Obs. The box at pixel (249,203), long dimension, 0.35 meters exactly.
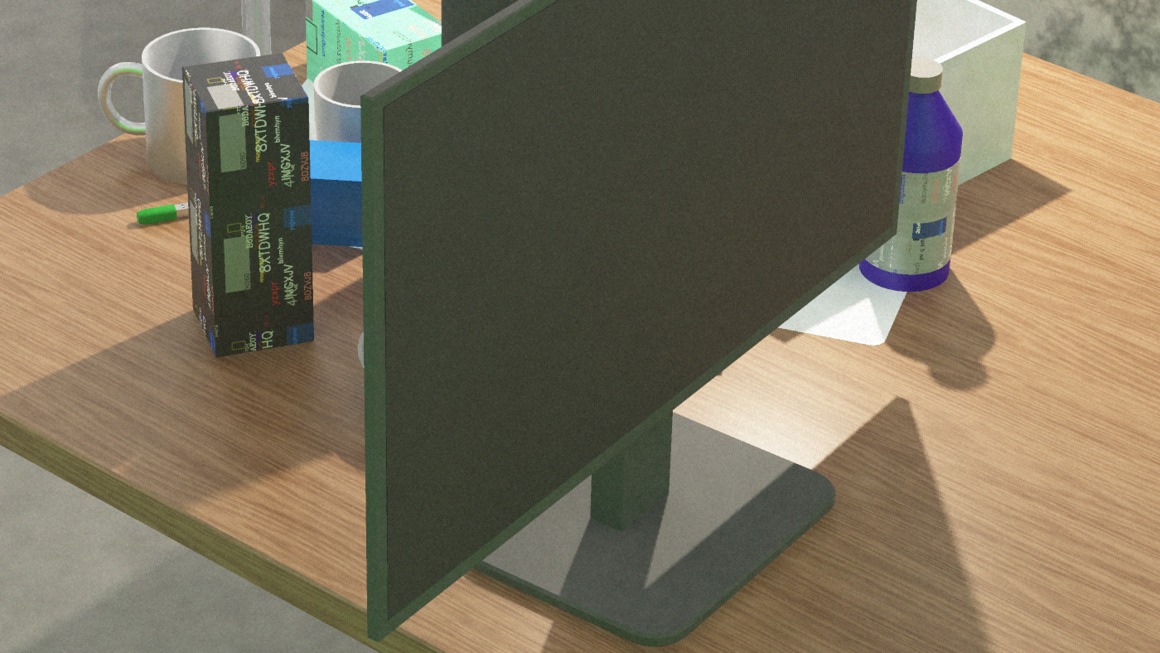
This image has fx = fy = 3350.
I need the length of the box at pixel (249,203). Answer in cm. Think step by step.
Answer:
Real span = 35.0 cm, as given
So the length is 35.0 cm.
